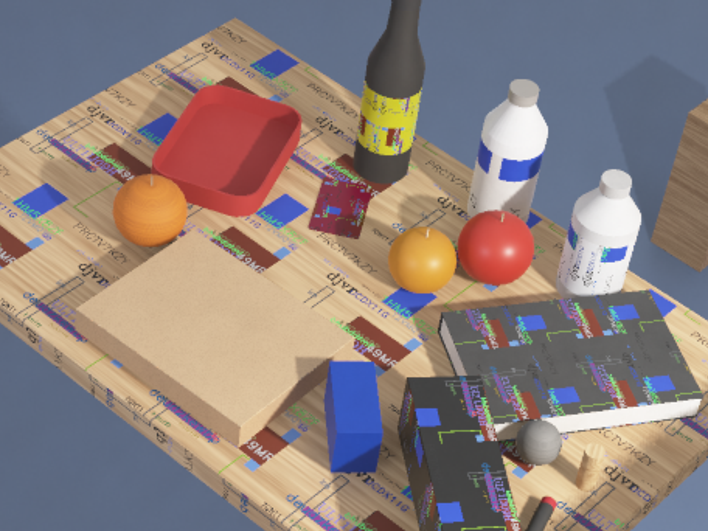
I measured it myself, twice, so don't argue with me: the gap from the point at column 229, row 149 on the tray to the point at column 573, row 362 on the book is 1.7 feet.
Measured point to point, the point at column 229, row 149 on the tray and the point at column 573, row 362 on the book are 1.7 feet apart.
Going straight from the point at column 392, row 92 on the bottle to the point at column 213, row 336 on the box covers 1.2 feet.
